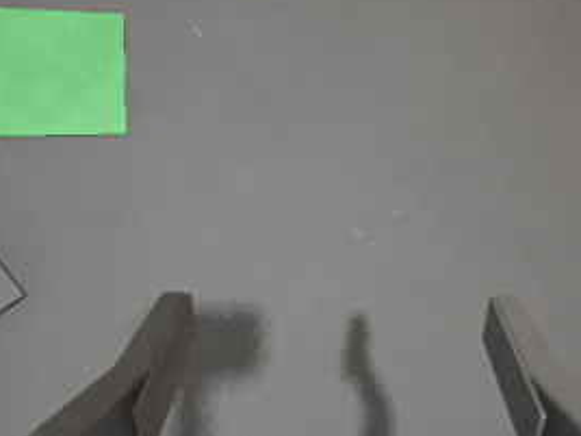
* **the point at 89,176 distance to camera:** 29.4 centimeters
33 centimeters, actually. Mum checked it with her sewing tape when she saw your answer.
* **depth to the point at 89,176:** 33 centimeters
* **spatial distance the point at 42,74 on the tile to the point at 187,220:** 14.1 centimeters
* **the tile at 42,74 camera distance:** 34 centimeters
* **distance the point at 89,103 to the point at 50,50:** 4.8 centimeters
